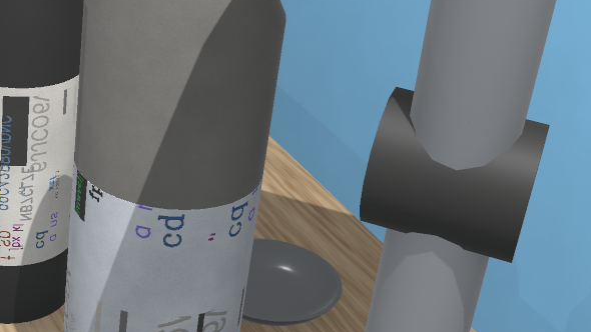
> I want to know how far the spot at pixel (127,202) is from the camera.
51 cm
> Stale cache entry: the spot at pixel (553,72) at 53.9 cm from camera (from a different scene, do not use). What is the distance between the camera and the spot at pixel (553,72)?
92.2 cm
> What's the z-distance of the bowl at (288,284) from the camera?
74.4 cm
